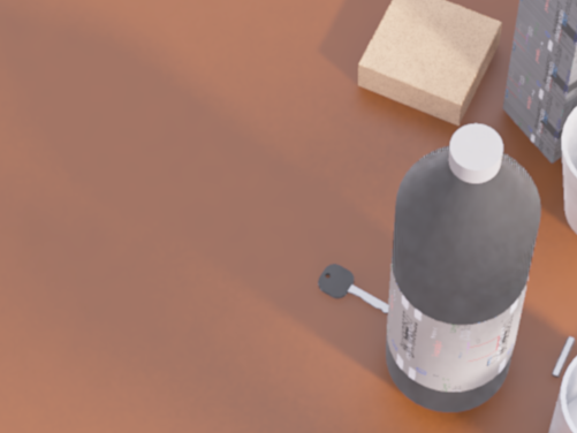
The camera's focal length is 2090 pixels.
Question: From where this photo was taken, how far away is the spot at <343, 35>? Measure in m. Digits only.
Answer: 1.59

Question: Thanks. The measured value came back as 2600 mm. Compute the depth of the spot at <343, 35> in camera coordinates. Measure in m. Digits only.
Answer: 2.6

